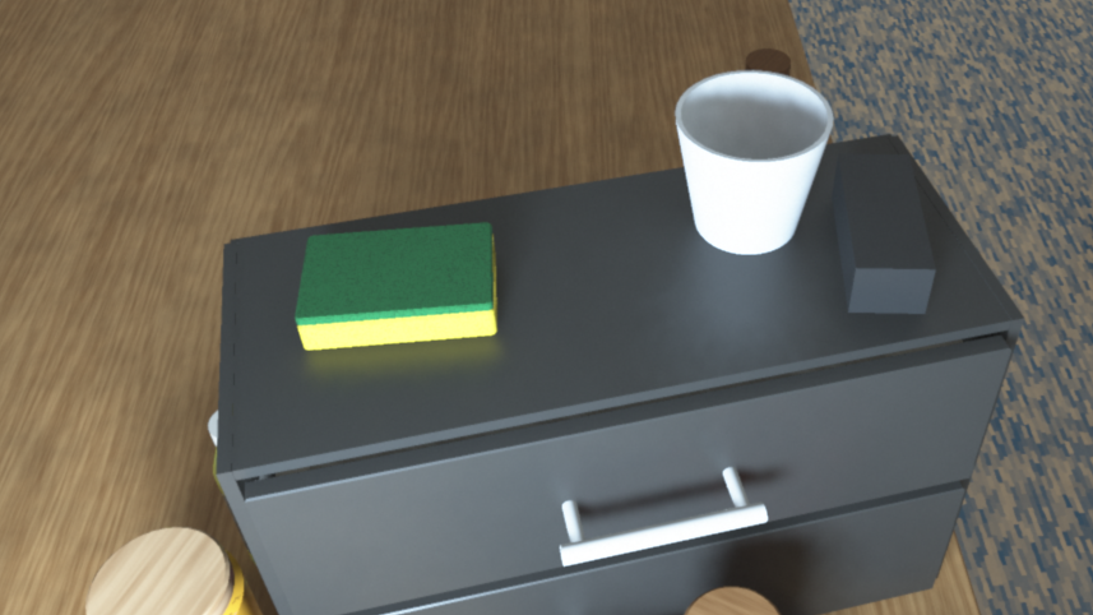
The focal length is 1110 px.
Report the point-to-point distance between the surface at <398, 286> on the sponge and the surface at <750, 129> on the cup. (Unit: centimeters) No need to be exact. 23
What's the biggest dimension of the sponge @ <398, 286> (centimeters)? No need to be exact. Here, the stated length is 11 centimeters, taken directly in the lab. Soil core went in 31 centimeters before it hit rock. 11
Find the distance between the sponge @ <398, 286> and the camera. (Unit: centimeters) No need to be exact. 63
